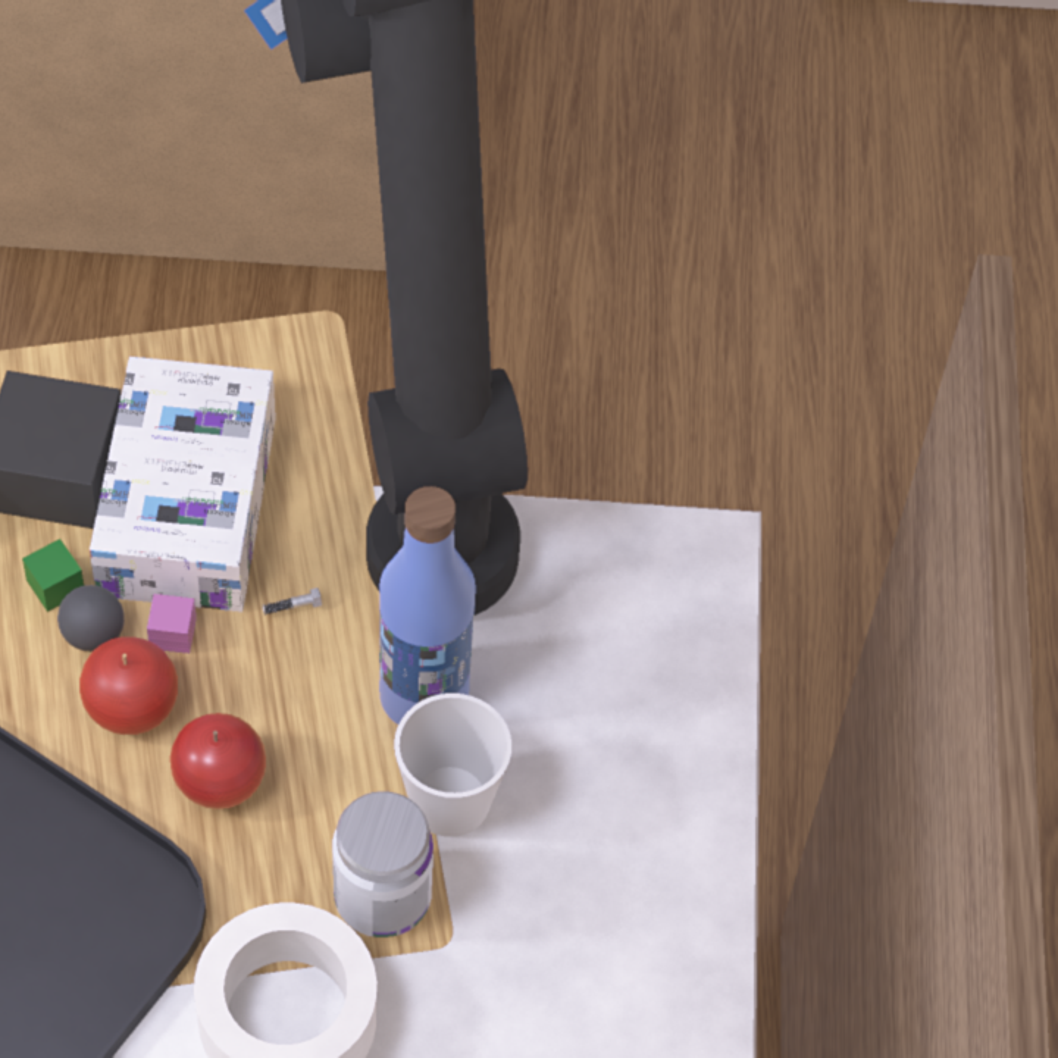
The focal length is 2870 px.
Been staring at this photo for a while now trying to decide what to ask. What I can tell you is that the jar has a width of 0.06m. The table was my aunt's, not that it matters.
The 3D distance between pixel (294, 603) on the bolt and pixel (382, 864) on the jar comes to 0.26m.
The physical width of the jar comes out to 0.06m.
